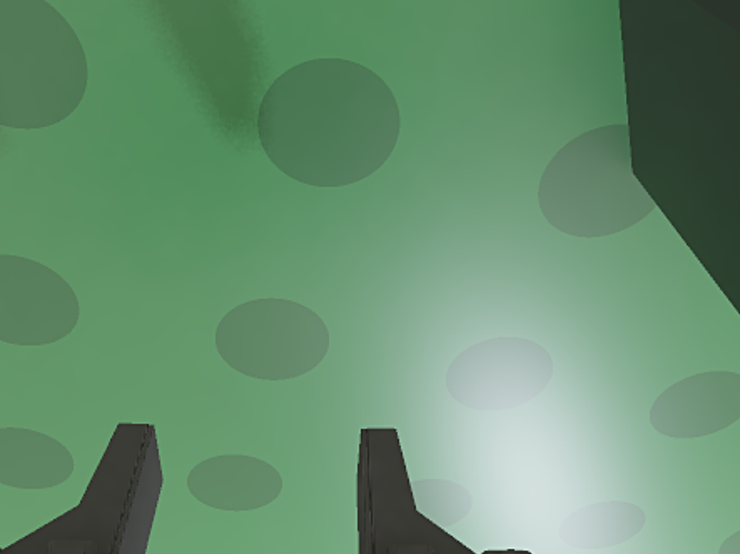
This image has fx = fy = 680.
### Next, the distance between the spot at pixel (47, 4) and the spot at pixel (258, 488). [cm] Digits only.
13.4

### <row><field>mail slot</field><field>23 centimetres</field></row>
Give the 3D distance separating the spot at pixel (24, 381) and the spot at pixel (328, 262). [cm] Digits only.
7.9

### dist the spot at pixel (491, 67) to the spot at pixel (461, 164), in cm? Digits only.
1.9

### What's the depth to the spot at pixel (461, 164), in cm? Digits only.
12.9

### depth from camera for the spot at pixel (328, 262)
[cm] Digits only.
14.1

